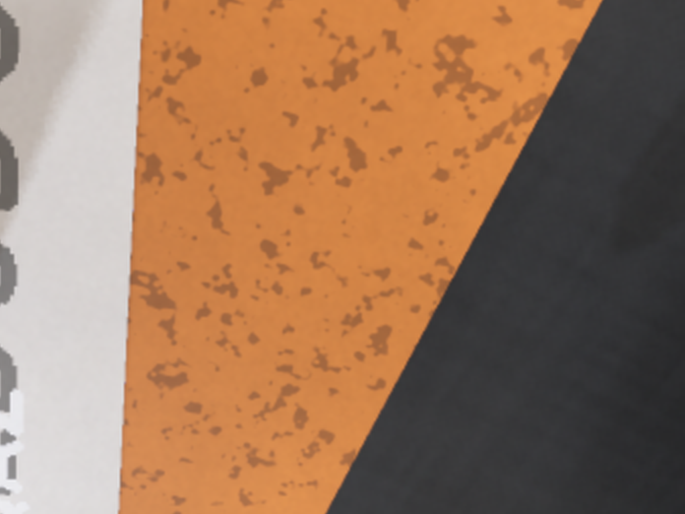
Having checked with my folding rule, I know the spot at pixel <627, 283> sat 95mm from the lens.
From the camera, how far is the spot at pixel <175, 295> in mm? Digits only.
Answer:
92
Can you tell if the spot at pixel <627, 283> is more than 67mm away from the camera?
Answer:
Yes.
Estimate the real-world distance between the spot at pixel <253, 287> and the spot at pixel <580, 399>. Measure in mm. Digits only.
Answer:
28
